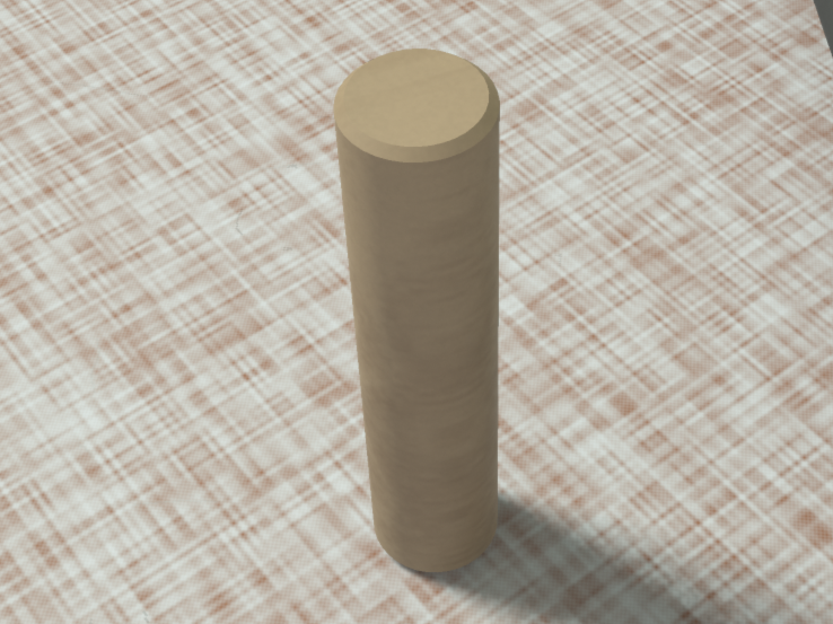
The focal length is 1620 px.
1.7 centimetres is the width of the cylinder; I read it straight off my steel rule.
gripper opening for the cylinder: 1.7 centimetres
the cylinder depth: 18.2 centimetres
